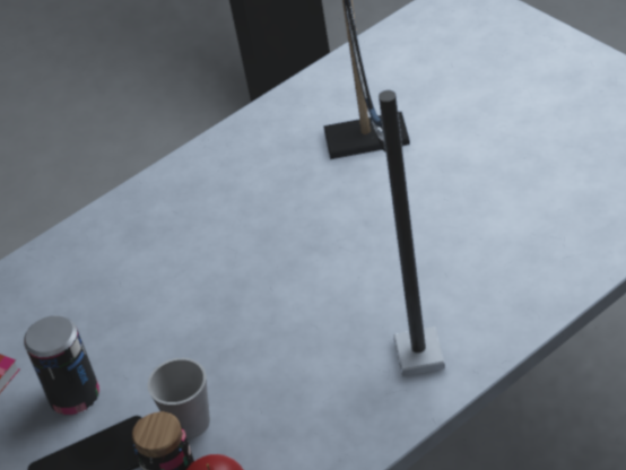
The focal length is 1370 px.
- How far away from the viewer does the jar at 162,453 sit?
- 5.1 ft.
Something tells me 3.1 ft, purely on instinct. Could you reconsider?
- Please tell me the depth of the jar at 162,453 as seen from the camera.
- 5.1 ft.
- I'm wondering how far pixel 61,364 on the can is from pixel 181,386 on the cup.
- 0.5 ft.
